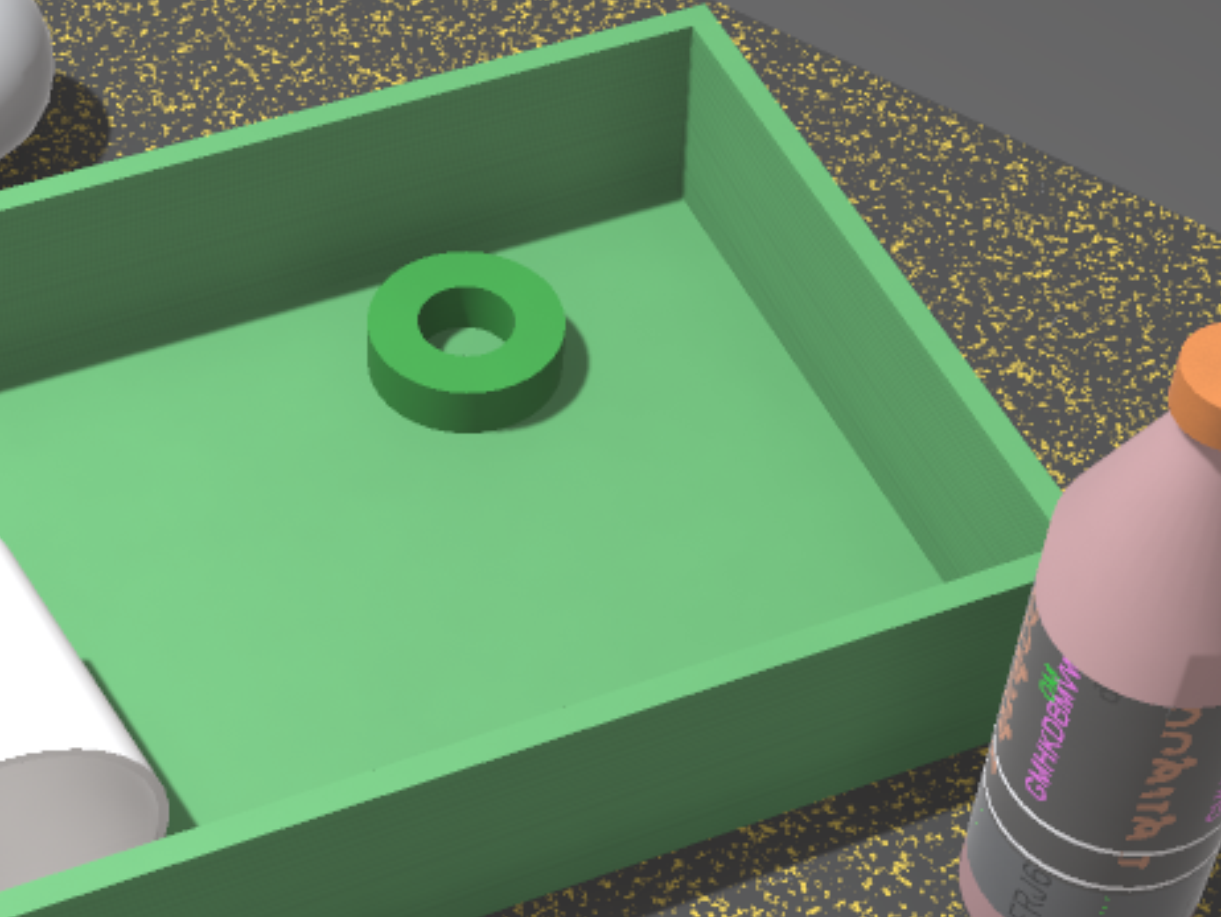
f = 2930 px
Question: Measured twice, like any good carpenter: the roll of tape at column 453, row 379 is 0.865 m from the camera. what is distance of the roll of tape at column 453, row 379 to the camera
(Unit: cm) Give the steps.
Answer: Depth ≈ 86.5 cm, as given
There's nothing to calculate: the depth is 86.5 cm.
